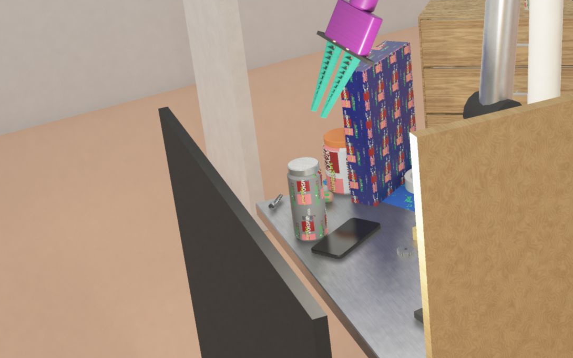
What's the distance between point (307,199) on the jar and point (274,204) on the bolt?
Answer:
0.6 ft.
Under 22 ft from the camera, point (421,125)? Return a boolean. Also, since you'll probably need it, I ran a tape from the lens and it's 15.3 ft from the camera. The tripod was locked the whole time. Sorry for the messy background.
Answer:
True.
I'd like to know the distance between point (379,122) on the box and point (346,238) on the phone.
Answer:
0.8 ft.
